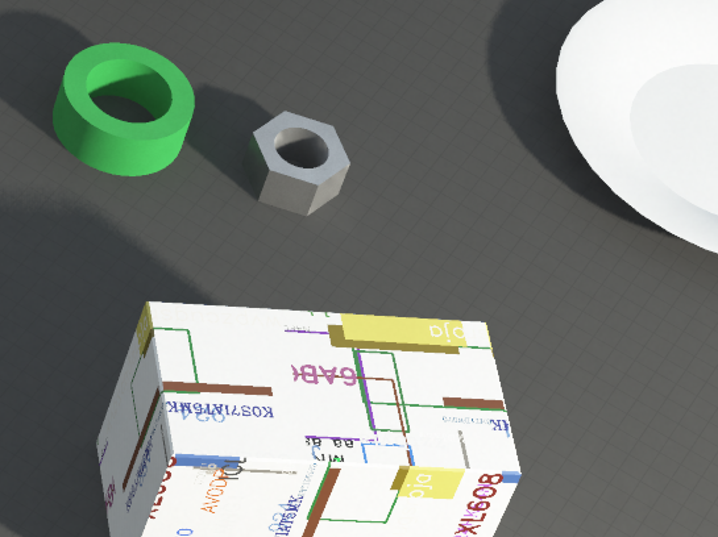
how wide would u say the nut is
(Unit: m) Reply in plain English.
The nut measures 0.04 meters across.
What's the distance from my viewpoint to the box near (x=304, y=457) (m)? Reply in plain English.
Measured from the camera, the box near (x=304, y=457) is 1.37 meters away.
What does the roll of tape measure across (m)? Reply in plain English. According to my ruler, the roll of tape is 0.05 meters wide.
The span of the roll of tape from edge to edge is 0.05 meters.
